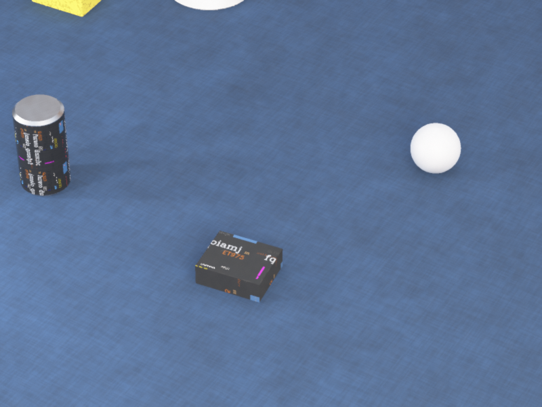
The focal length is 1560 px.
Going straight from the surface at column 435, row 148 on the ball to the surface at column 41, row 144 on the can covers 0.51 metres.
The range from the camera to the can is 1.98 metres.
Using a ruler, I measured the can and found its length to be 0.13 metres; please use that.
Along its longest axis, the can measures 0.13 metres.
